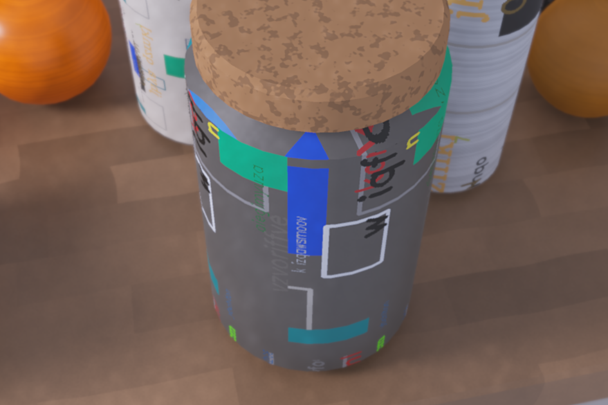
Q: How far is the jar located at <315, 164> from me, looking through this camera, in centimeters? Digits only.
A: 23.4
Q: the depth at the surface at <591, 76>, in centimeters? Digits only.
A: 37.2
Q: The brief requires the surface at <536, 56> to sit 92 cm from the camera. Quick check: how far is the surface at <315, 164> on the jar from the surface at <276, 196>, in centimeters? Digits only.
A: 1.9
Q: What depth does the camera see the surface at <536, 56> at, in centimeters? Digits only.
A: 38.8
